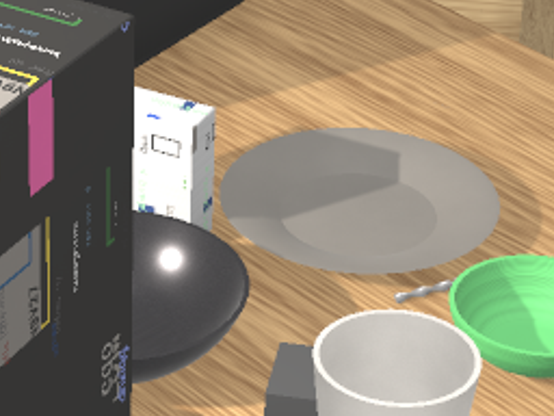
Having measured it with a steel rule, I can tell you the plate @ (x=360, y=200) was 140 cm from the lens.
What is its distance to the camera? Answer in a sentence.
The camera is 140 cm from the plate @ (x=360, y=200).
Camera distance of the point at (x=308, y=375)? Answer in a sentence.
That's 120.4 cm.
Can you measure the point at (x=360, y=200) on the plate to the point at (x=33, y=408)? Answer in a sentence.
I get 43.7 cm.
